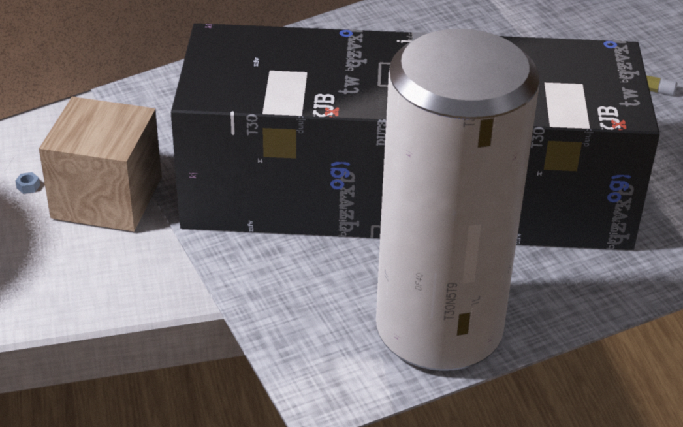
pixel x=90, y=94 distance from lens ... 66.6 cm
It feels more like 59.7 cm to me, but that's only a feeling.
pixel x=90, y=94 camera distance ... 66.6 cm
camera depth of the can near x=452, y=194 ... 45.8 cm
